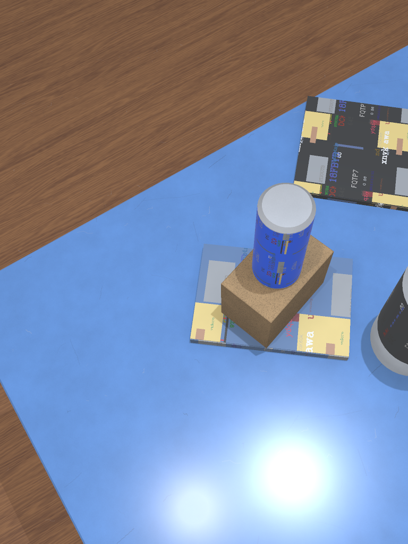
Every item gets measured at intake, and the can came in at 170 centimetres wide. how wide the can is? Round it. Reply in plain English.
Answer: That 170 centimetres doesn't fit this picture. I'd estimate 5 centimetres.
